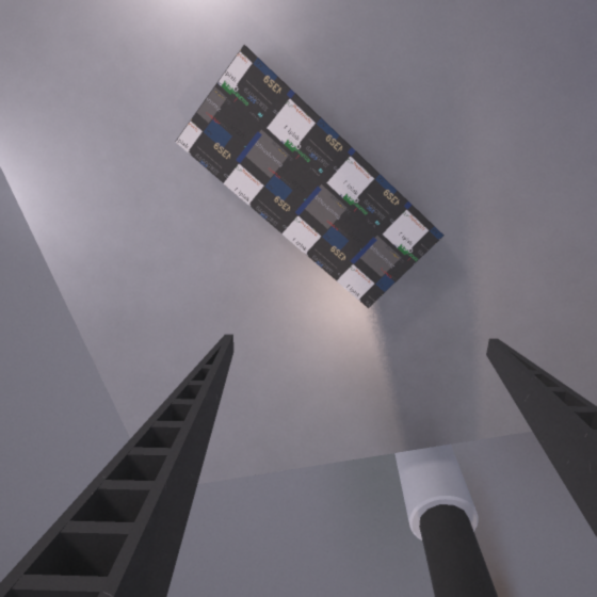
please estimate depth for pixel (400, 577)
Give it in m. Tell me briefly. That's 1.955 m.
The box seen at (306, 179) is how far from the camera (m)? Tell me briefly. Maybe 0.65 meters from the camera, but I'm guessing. I'd say 0.388 m.
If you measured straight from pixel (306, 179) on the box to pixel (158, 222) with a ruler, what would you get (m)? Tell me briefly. I get 0.182 m.
